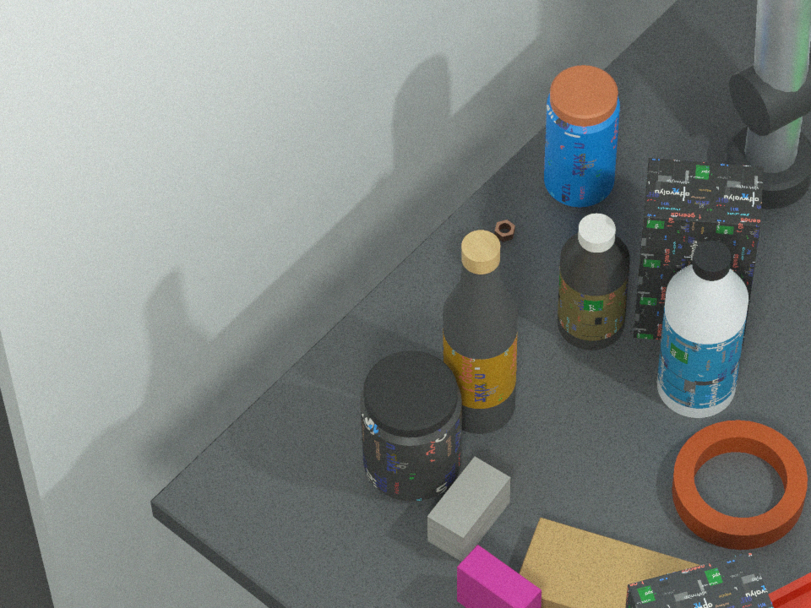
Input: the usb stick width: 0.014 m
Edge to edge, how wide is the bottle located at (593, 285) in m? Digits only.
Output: 0.06
